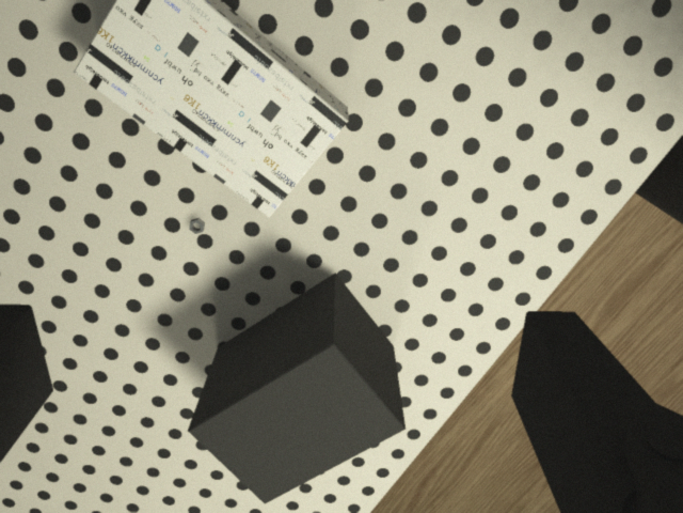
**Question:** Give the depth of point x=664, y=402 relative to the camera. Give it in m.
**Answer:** 1.636

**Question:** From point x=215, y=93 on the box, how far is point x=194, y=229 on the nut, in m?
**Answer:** 0.114

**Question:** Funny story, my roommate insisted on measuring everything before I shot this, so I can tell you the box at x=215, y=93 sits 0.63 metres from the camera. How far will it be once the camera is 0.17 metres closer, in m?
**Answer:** 0.46

